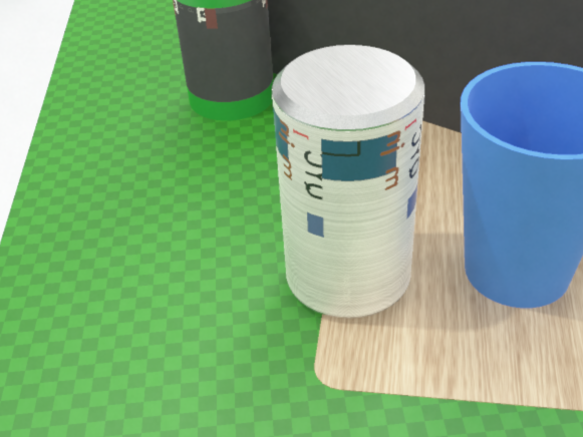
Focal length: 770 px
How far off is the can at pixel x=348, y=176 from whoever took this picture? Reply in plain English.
The can at pixel x=348, y=176 sits about 32.5 centimeters away.
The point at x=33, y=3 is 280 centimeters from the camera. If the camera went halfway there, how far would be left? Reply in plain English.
Going by the figure you gave, it's 140 centimeters.
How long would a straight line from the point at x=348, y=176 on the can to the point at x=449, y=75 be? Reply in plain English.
20.8 centimeters
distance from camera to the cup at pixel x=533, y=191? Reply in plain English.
35.6 centimeters.
